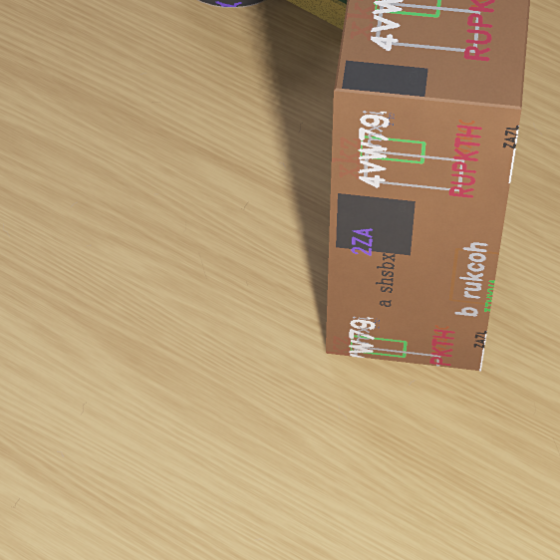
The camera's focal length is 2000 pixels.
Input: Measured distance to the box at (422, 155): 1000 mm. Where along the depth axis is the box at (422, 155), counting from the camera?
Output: The camera sees the box at (422, 155) at a depth of 1000 mm.
